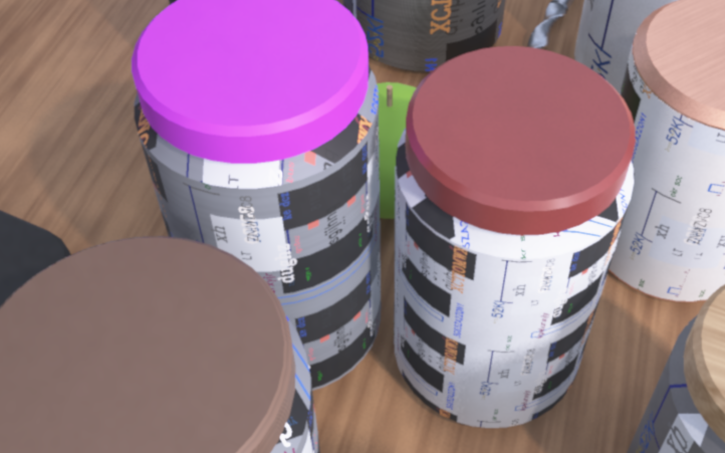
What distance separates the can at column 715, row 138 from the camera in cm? 31.5 cm
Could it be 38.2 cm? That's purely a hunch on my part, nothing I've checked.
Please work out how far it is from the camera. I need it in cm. 31.5 cm
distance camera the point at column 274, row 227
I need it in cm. 28.5 cm
